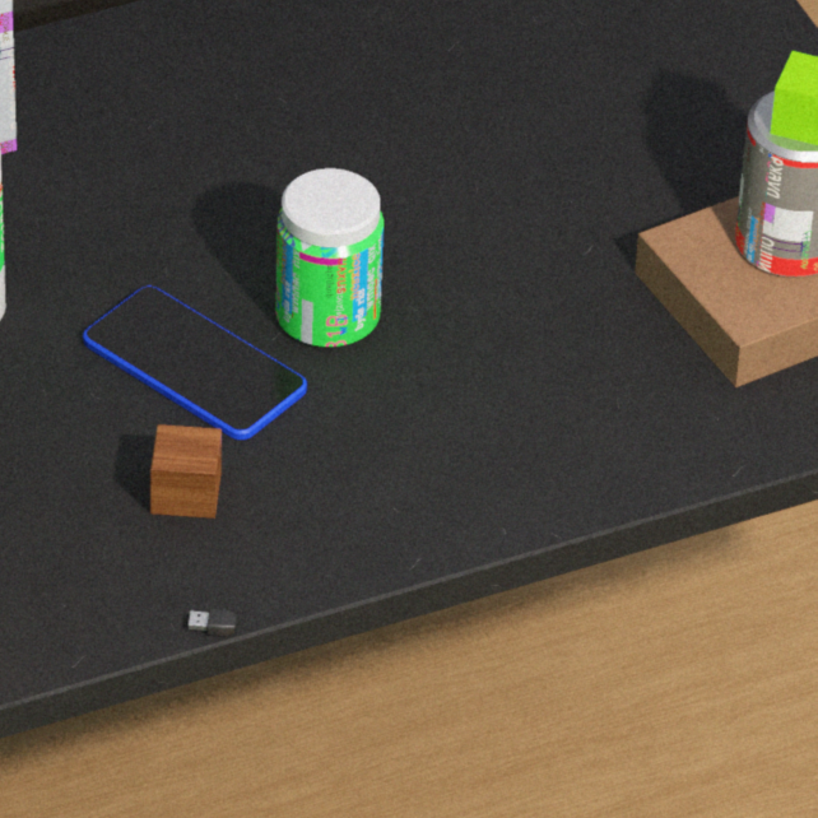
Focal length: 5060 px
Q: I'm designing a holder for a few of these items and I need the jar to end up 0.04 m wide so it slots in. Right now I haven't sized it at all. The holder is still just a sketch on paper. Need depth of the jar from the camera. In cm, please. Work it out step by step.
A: Physical span ≈ 6.9 cm
Endpoints: (276, 256), (381, 258)
Span in pixels = √((381 − 276)² + (258 − 256)²) = 105 px
Distance = focal length × physical span ÷ span in pixels = 5060 × 6.9 ÷ 105 = 332.5 cm
